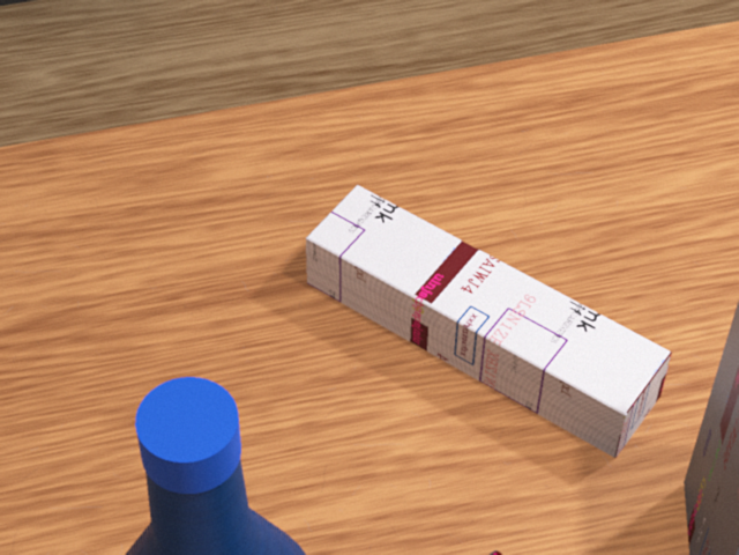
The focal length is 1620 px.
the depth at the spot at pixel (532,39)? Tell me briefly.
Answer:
Around 2402 millimeters.
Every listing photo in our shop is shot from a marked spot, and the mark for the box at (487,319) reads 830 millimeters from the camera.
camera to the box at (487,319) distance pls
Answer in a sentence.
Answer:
The camera is 830 millimeters from the box at (487,319).
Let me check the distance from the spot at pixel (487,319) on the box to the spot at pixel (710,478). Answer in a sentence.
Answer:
I get 147 millimeters.
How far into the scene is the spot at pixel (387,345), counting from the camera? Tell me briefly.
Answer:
Depth: 869 millimeters.
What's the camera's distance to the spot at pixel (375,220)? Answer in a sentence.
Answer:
It's 872 millimeters away.
